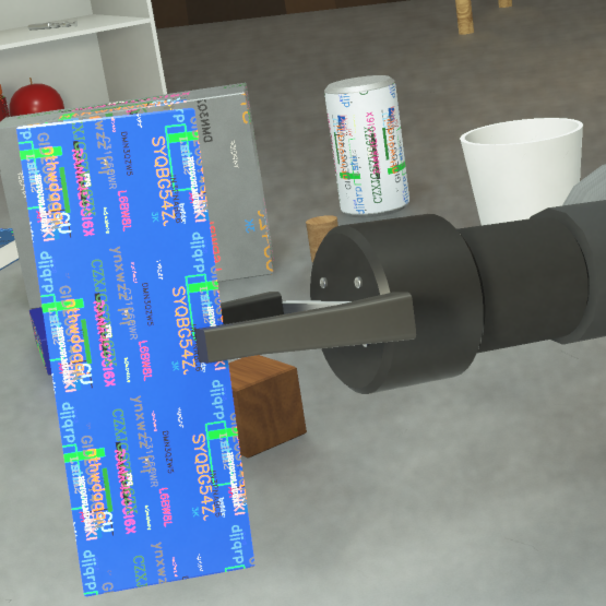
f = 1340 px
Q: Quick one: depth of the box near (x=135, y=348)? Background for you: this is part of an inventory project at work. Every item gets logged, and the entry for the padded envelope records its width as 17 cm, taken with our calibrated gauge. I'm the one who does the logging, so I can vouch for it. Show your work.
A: Actual span: about 5.6 cm
Edge pixels: (50, 362), (195, 341)
Span in the image = sqrt((195 - 50)^2 + (362 - 341)^2) = 147 px
Depth = focal length * actual span / span in the image = 1340 * 5.6 / 147 = 51.0 cm
